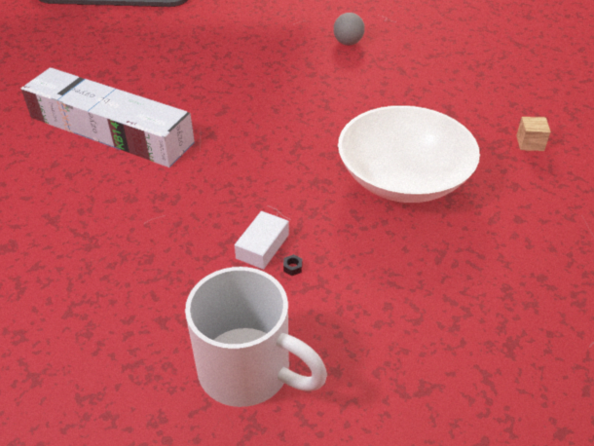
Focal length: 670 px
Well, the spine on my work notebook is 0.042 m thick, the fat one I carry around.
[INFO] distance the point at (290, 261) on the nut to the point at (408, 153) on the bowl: 0.19 m
